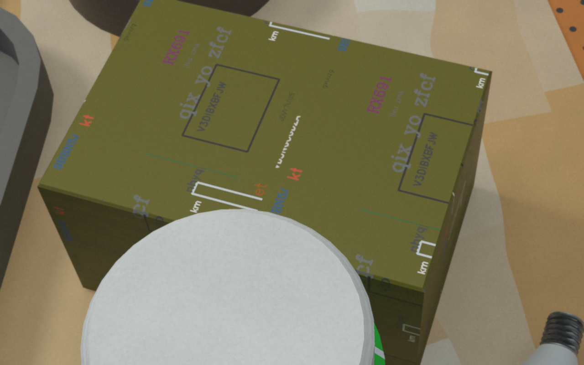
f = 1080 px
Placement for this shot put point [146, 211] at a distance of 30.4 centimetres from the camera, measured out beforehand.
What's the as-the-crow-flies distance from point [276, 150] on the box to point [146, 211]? 4.2 centimetres
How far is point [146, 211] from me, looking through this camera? 30.4 centimetres
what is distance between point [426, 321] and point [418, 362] 1.5 centimetres
